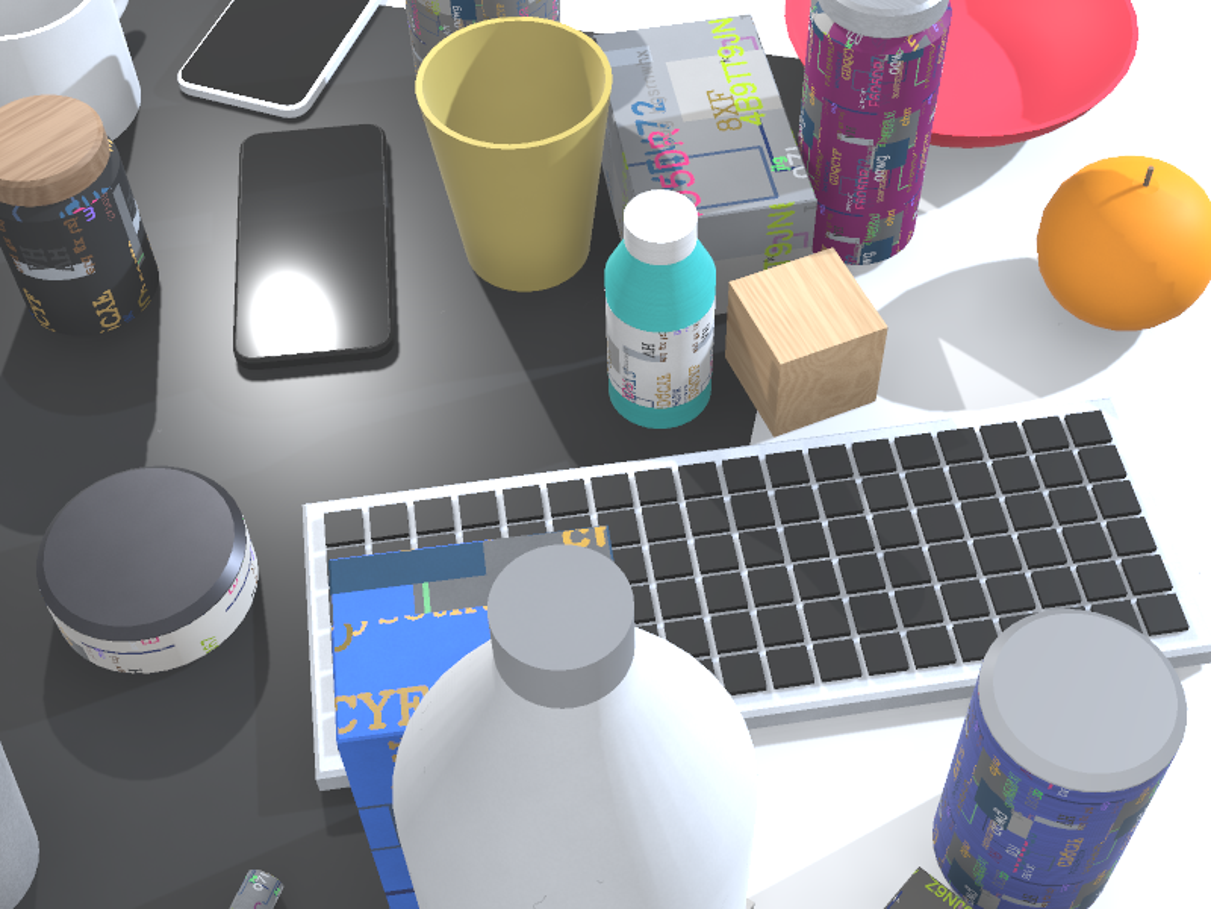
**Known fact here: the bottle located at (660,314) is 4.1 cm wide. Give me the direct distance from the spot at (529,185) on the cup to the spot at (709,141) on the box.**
It comes to 8.2 cm.

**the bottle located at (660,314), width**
4.1 cm, going by the figure you gave.

